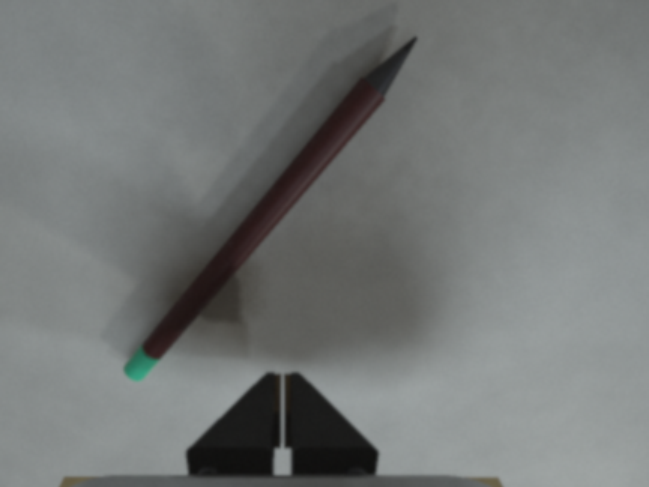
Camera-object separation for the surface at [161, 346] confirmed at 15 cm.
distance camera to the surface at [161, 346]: 15 cm
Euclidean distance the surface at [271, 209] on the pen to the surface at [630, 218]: 11.1 cm
